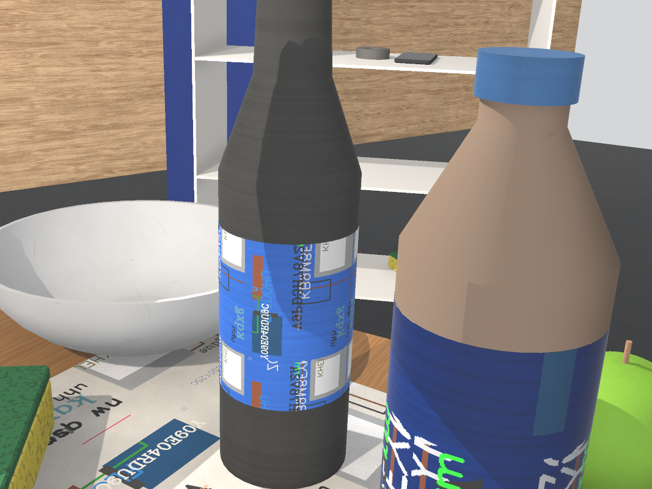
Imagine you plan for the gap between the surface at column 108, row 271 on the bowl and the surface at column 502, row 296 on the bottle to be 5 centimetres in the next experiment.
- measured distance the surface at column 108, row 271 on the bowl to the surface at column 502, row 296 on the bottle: 38 centimetres
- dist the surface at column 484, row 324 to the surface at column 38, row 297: 26 centimetres
